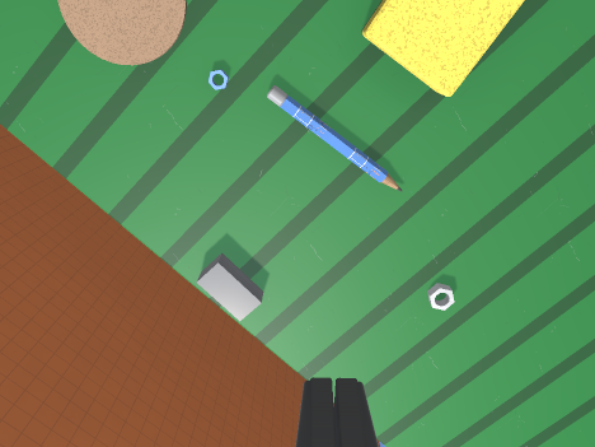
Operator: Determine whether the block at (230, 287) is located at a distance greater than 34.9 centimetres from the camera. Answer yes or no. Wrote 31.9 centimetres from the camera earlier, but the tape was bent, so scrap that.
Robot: Yes
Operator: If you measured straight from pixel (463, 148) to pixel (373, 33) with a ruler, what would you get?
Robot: Around 11.9 centimetres, point to point.
